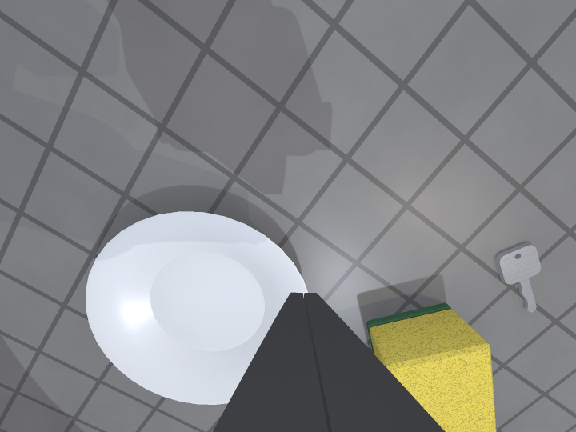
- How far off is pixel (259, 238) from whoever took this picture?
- 14.1 centimetres
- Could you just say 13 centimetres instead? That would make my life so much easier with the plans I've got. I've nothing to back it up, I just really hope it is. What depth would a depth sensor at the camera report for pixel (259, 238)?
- 14.1 centimetres
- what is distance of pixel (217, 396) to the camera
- 17.4 centimetres
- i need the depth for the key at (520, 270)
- 16.4 centimetres
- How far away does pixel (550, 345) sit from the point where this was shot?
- 18.4 centimetres
